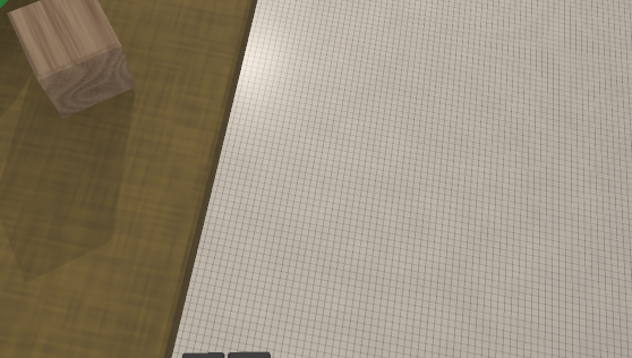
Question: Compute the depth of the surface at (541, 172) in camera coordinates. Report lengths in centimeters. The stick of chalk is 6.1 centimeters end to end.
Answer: About 98 centimeters.

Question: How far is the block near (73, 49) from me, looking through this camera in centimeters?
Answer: About 21 centimeters.

